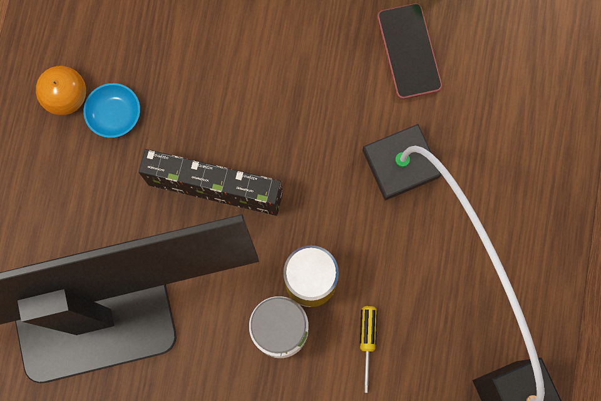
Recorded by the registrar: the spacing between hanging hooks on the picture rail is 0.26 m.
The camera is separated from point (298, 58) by 1.46 m.
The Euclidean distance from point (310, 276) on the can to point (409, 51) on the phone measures 0.4 m.
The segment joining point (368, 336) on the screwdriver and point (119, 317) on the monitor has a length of 0.36 m.
